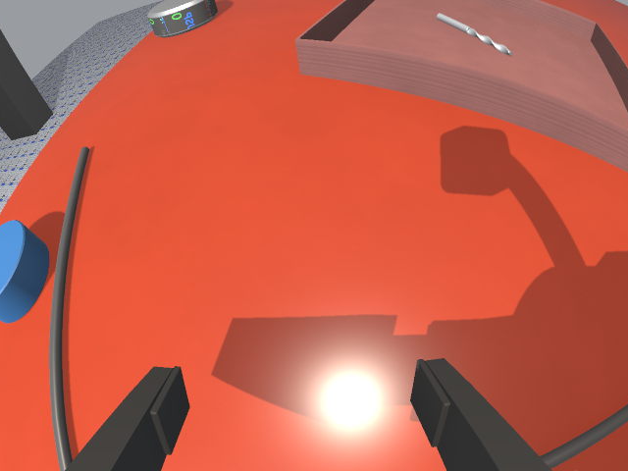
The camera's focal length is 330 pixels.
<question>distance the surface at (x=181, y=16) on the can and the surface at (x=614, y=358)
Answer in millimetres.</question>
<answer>456</answer>
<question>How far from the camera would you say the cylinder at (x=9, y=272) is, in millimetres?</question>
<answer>123</answer>
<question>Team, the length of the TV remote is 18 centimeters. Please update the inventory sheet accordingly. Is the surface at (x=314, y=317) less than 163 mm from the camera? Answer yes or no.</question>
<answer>yes</answer>
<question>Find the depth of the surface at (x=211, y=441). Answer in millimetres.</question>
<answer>102</answer>
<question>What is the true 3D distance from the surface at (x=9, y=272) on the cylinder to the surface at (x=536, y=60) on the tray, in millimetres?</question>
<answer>409</answer>
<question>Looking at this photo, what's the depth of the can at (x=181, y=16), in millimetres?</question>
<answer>295</answer>
